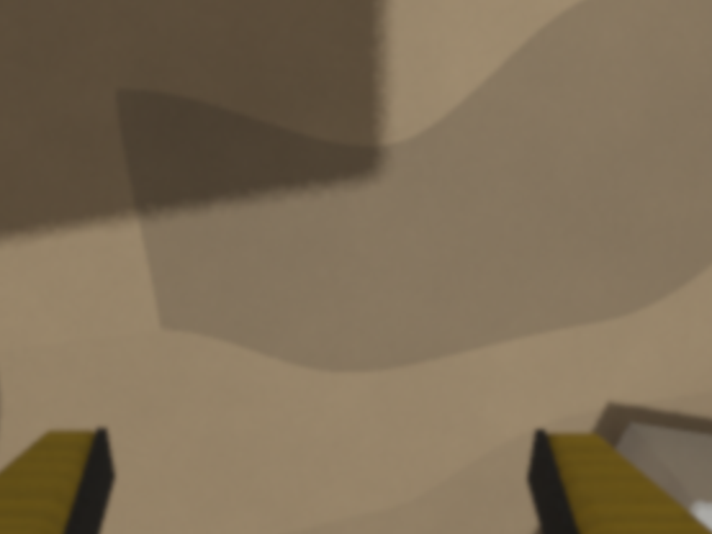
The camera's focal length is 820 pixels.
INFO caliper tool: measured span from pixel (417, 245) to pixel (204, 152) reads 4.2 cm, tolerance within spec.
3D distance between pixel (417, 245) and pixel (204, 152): 4.2 cm.
